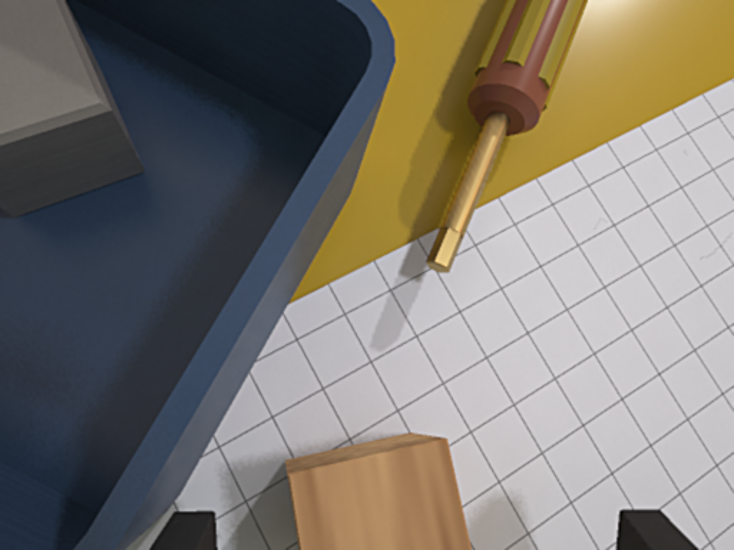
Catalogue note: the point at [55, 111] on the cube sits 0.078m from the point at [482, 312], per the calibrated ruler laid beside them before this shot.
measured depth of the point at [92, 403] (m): 0.088
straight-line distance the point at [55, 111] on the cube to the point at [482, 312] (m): 0.078
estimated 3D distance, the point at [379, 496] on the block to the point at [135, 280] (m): 0.055
